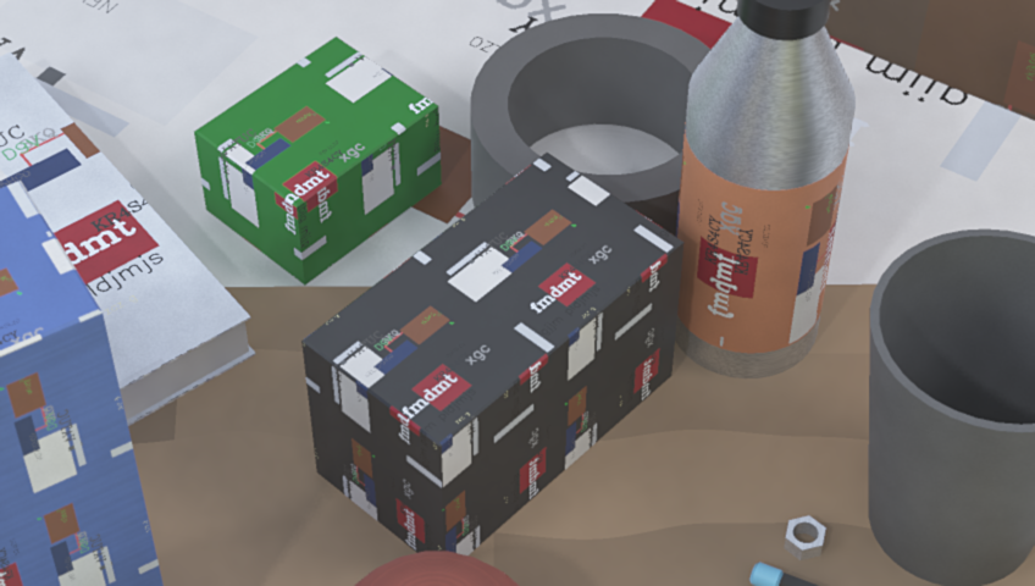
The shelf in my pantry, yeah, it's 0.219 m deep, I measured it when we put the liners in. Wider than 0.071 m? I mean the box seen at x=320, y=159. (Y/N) Y
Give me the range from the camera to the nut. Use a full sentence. Relative to the camera, the nut sits at a depth of 0.744 m.
